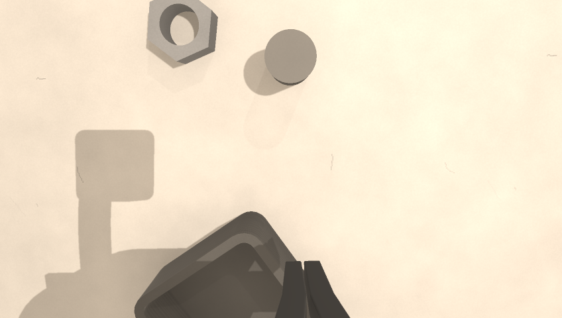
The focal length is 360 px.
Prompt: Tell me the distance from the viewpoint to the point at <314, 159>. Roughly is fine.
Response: 0.21 meters

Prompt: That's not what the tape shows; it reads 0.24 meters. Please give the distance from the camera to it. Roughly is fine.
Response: 0.24 meters

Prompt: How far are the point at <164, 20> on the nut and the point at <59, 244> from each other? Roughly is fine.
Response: 0.17 meters

